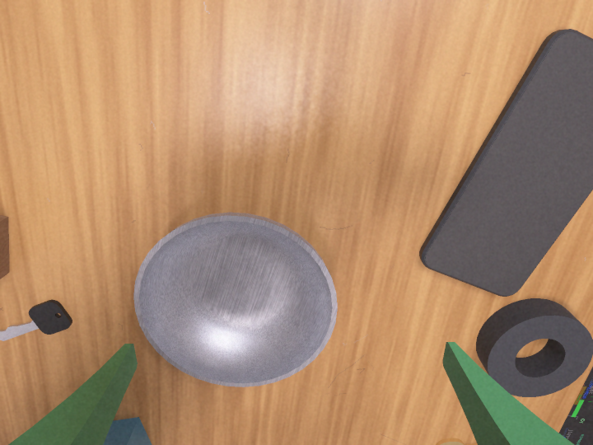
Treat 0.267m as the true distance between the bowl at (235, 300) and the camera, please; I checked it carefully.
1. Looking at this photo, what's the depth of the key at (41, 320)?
Roughly 0.275m
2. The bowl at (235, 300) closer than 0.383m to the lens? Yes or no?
Yes
